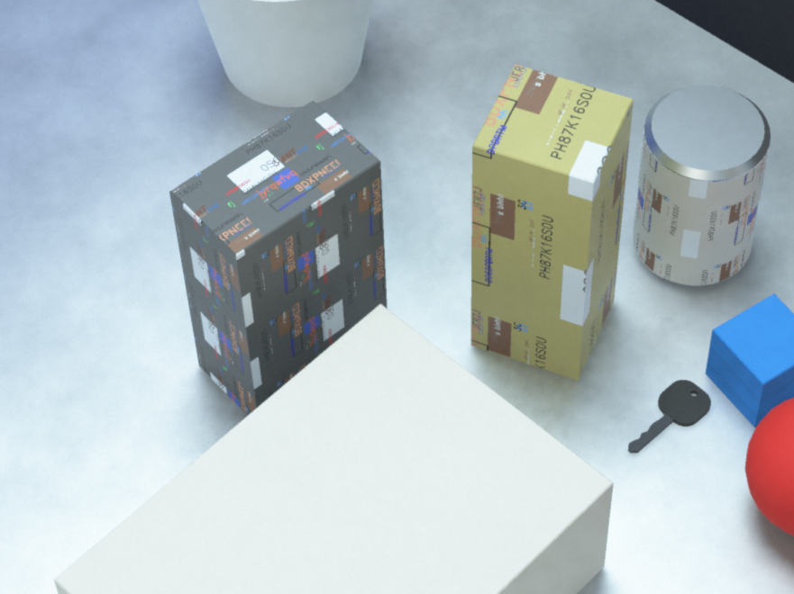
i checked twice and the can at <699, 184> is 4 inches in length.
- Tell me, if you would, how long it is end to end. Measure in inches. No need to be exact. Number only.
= 4
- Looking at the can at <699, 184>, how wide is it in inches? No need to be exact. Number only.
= 2
